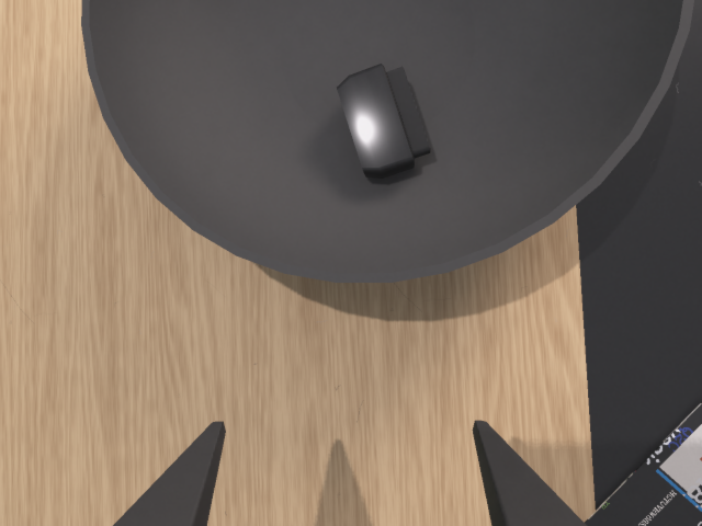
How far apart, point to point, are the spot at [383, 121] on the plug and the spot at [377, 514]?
6.1 in
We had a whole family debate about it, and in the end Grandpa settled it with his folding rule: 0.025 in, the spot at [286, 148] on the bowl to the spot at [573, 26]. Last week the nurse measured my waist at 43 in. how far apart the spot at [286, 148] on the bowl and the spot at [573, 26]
About 4.6 in, going by the photo. Is 0.025 in a typo?
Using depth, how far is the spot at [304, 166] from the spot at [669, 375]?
6.3 in
